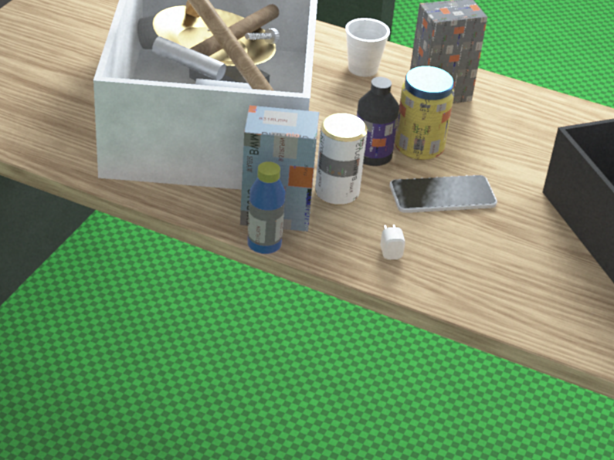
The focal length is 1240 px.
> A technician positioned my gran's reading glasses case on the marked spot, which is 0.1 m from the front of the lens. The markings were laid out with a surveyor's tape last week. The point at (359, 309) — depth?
The depth is 2.57 m.
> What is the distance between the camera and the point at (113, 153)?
It's 1.79 m away.
